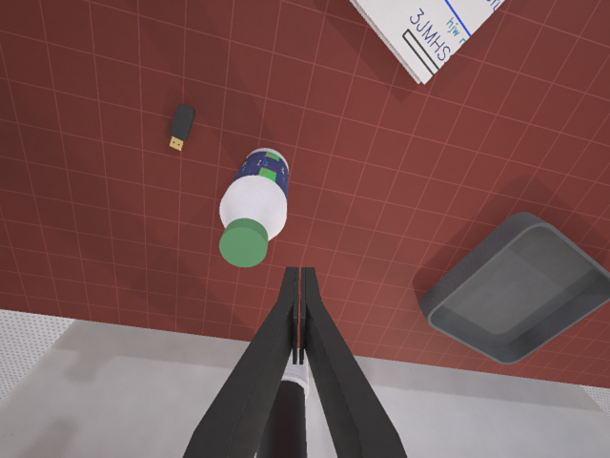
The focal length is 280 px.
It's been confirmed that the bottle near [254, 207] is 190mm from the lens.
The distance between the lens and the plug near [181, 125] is 283mm.
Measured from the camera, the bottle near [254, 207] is 190mm away.
